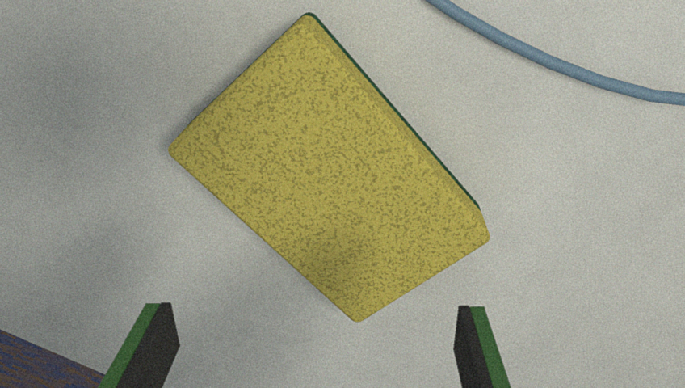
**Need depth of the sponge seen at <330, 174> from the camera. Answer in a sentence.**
The distance from the camera to the sponge seen at <330, 174> is 18.8 cm.

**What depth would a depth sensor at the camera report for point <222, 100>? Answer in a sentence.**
The camera is separated from point <222, 100> by 17.7 cm.

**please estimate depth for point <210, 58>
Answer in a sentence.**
Along the camera's viewing axis, point <210, 58> is 19.6 cm out.

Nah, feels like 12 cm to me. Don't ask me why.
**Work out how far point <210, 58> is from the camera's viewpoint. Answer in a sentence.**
The z-distance from the camera to point <210, 58> is 19.6 cm.

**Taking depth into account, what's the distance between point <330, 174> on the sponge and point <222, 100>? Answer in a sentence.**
The segment joining point <330, 174> on the sponge and point <222, 100> has a length of 4.6 cm.

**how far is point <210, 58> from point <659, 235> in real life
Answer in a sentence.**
The segment joining point <659, 235> and point <210, 58> has a length of 20.4 cm.

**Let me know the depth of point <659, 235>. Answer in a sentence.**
The distance from the camera to point <659, 235> is 22.3 cm.

